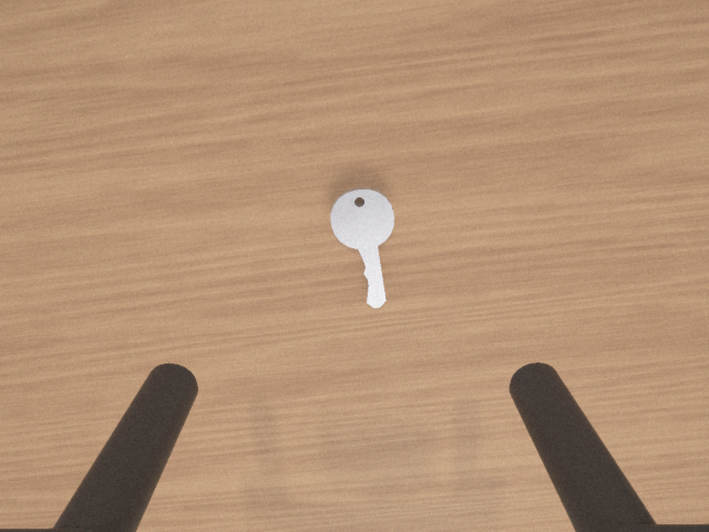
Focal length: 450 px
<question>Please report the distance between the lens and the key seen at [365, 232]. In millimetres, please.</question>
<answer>About 183mm</answer>
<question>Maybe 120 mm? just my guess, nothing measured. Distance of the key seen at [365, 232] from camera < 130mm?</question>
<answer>No</answer>
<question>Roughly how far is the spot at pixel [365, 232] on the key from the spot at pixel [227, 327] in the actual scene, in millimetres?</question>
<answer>About 79mm</answer>
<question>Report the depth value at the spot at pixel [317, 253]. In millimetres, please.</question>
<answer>About 191mm</answer>
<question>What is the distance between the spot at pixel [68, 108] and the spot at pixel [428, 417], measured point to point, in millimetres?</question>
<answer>About 207mm</answer>
